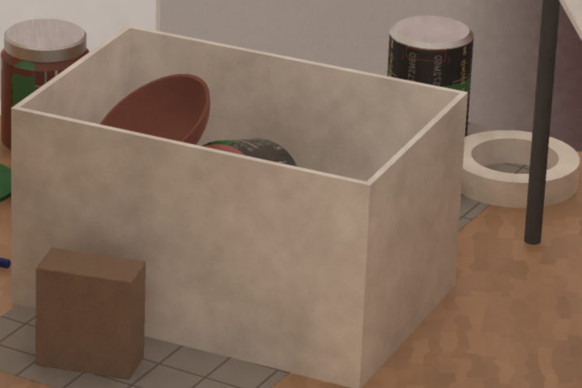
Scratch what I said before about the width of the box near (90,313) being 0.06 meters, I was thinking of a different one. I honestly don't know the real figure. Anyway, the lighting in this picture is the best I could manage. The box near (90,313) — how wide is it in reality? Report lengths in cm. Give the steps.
Distance: about 221.3 cm
Endpoints: (35, 311), (144, 315)
Size in pixels = sqrt((144 - 35)^2 + (315 - 311)^2) = 109 px
Focal length: about 2920 px
Real size = distance * size in pixels / focal length = 221.3 * 109 / 2920 = 8.3 cm
